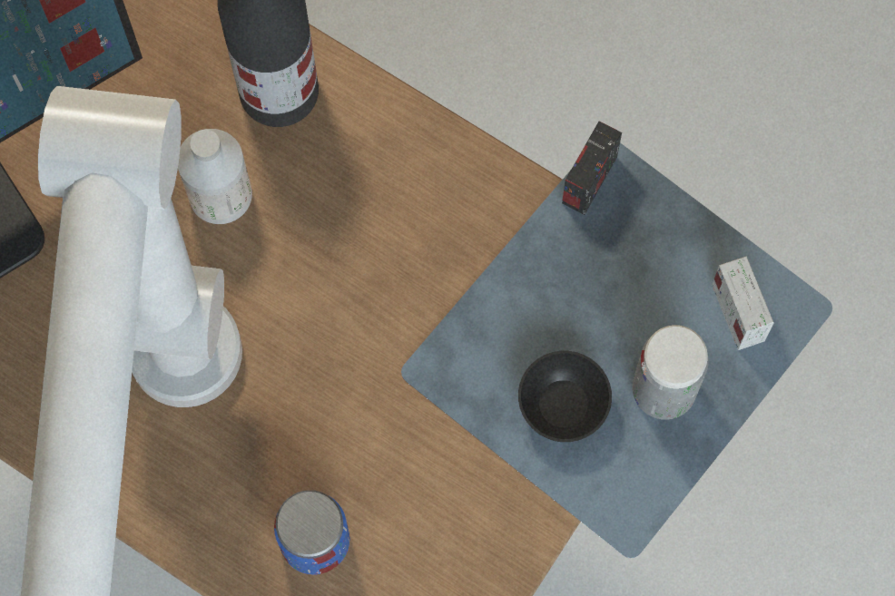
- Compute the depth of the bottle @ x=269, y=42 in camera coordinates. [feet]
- 7.2 feet.
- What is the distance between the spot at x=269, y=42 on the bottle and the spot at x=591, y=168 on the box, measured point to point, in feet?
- 1.2 feet.
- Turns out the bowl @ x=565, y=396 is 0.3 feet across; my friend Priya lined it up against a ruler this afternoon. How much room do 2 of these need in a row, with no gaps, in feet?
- 0.6 feet.
